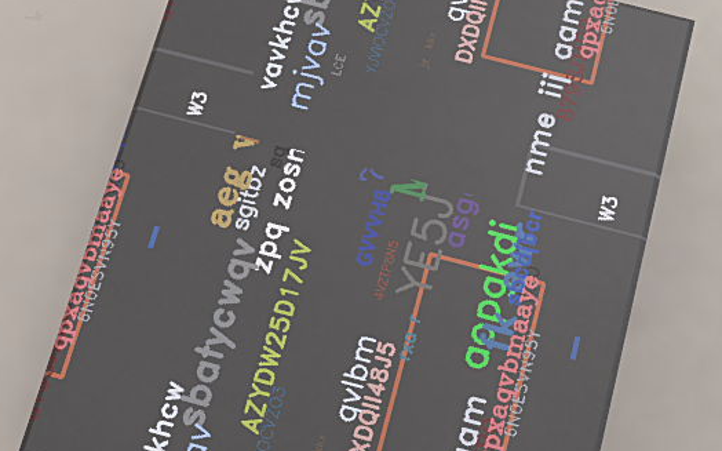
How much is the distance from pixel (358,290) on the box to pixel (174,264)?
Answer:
0.9 in
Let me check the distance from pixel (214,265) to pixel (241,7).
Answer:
1.4 in
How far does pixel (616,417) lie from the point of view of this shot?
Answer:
9.2 in
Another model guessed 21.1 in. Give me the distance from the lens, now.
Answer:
9.2 in
